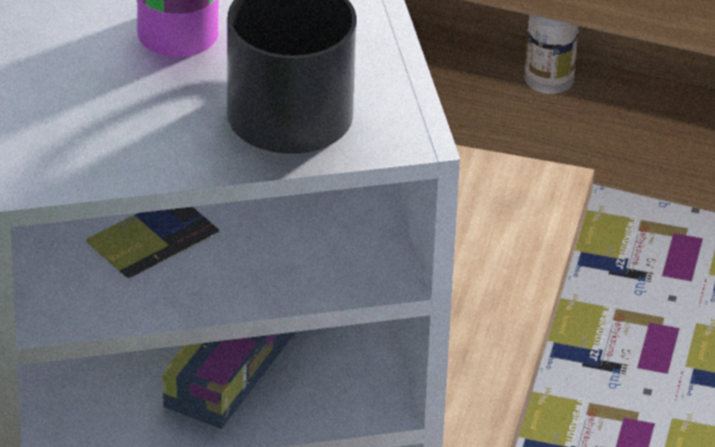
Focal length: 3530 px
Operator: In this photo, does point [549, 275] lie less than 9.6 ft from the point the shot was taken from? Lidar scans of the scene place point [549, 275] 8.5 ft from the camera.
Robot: yes
